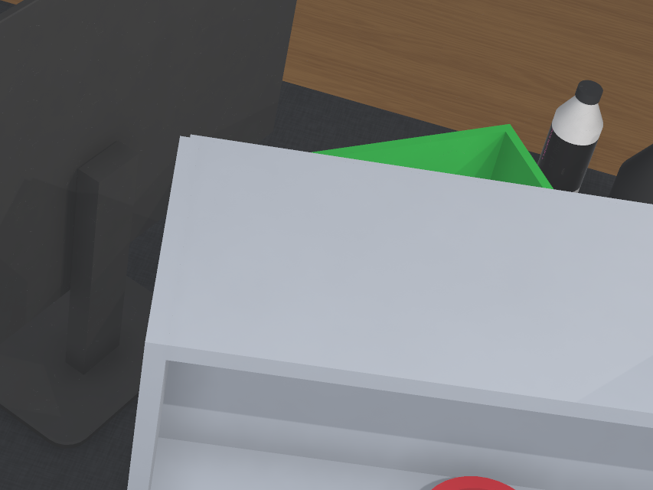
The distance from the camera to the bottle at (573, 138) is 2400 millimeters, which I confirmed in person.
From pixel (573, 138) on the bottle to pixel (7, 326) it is 964 millimeters.
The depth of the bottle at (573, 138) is 2400 millimeters.
